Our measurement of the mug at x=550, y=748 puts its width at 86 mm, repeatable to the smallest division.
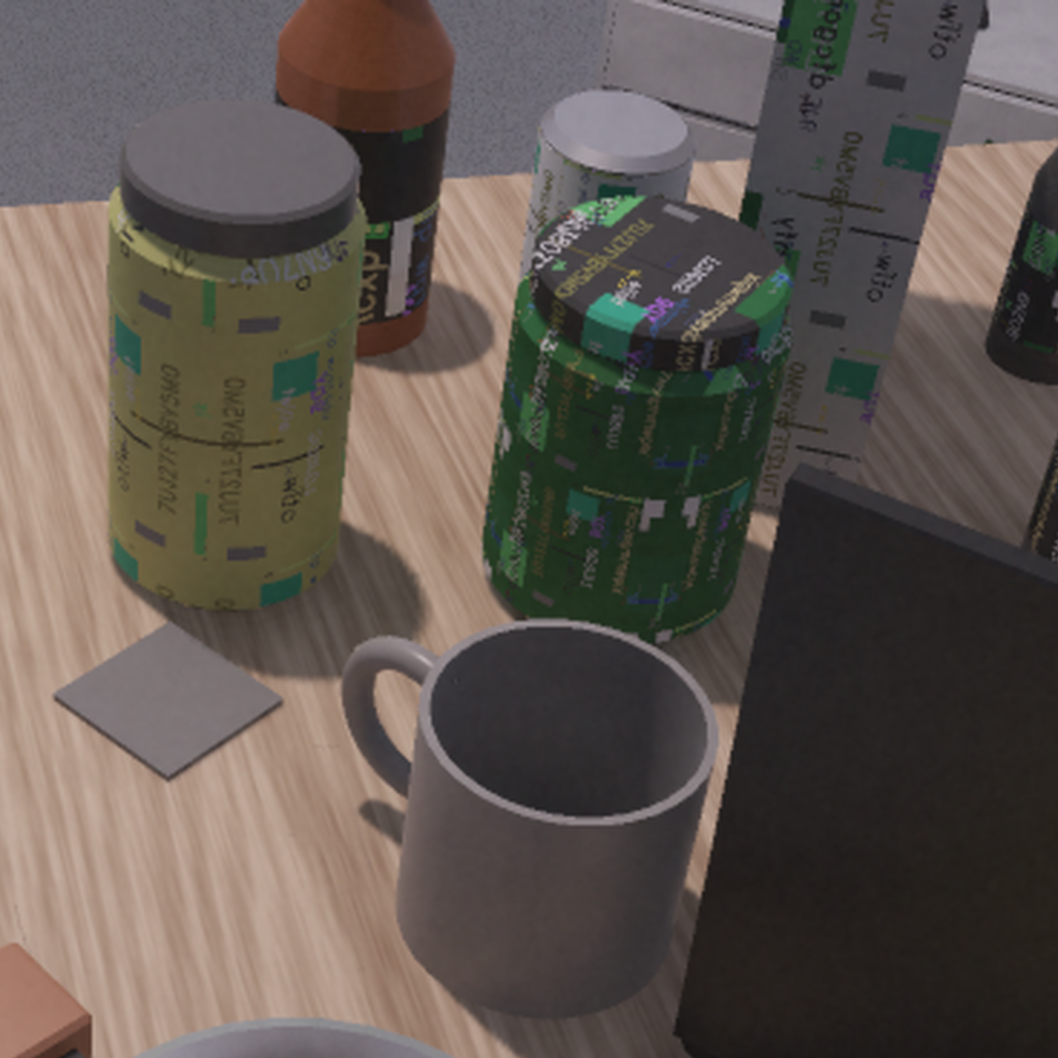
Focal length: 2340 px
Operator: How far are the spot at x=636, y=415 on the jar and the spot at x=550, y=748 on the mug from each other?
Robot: 107 mm
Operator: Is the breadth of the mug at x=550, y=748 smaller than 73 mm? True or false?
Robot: false
